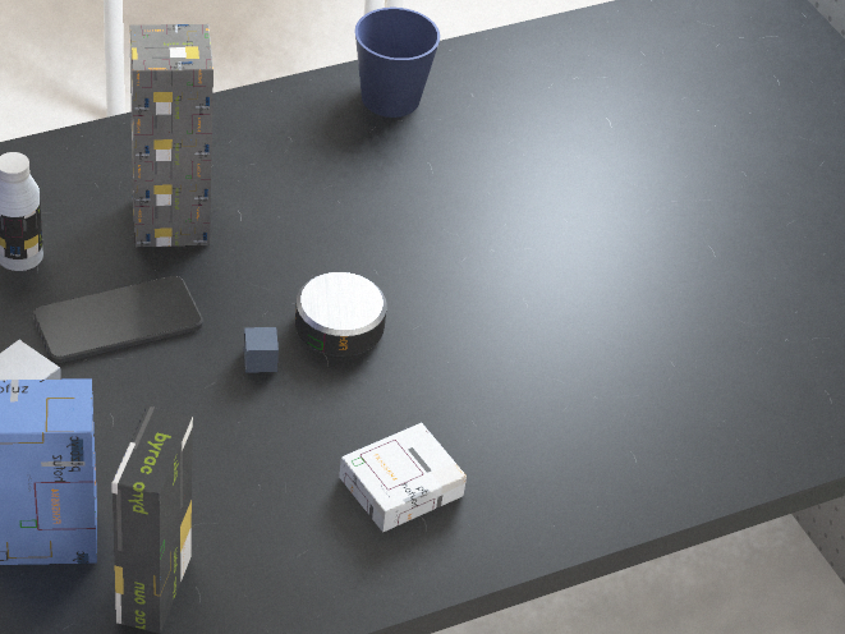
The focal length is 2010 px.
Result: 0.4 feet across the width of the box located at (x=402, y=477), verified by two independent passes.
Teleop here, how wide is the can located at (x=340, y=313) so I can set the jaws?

roughly 0.4 feet

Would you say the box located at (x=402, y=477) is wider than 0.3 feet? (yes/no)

yes

